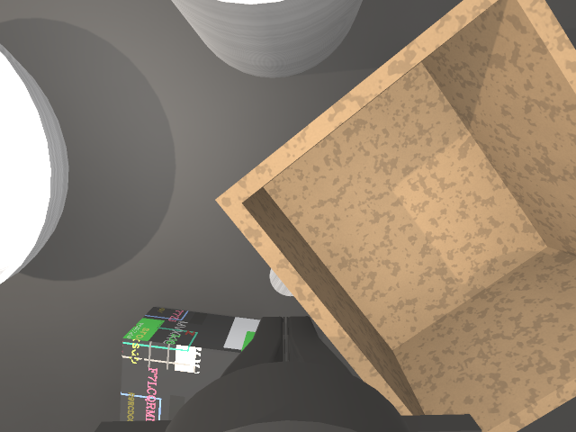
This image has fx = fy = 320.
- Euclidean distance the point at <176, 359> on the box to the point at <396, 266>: 12.3 centimetres
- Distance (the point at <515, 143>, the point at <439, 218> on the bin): 5 centimetres
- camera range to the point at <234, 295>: 18.8 centimetres
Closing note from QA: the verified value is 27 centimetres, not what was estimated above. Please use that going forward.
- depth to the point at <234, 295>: 27 centimetres
